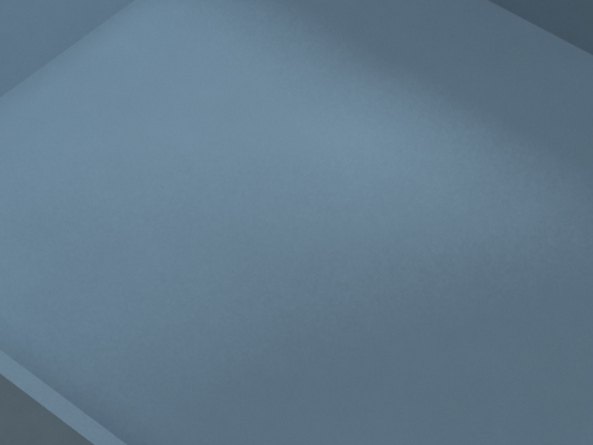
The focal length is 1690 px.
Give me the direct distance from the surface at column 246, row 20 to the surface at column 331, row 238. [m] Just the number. 0.122
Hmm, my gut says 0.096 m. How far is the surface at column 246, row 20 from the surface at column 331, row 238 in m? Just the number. 0.122
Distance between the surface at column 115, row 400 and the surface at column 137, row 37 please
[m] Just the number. 0.181
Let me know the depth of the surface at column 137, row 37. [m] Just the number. 0.681
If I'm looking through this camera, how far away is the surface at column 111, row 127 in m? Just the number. 0.646
